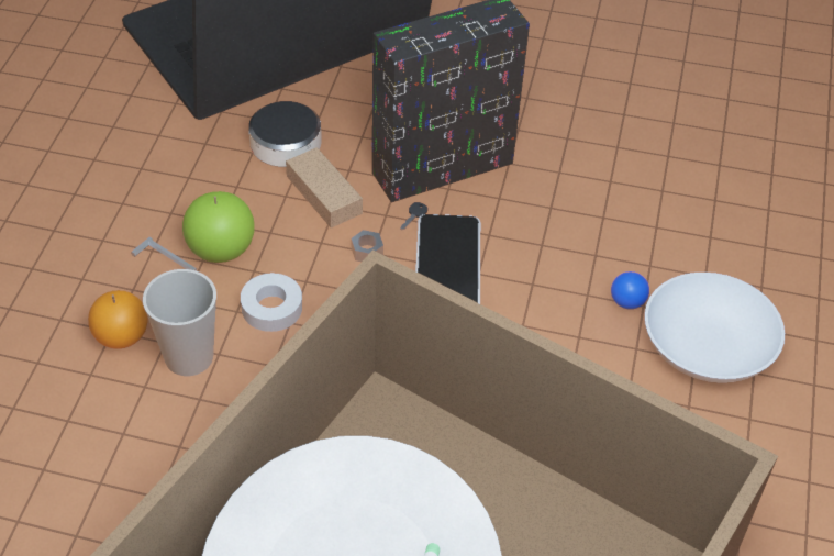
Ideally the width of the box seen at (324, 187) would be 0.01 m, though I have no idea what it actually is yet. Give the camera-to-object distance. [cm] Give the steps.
Real span ~ 4.8 cm
Opposite edges: (307, 201), (339, 174)
Span in the image = sqrt((339 - 307)**2 + (201 - 174)**2) = 42 px
Focal length ~ 1330 px
Depth = focal length * real span / span in the image = 1330 * 4.8 / 42 = 152.0 cm
